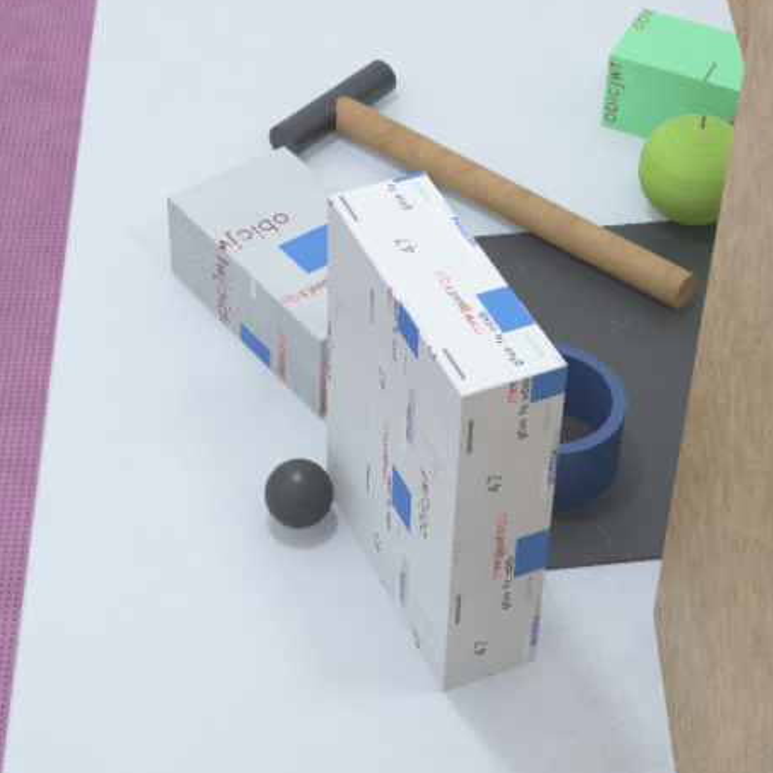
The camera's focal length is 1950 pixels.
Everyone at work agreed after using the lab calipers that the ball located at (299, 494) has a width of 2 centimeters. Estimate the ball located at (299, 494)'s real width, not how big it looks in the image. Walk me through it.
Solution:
Actual size = 2.0 cm (from the question)
Answer: 2.0 cm
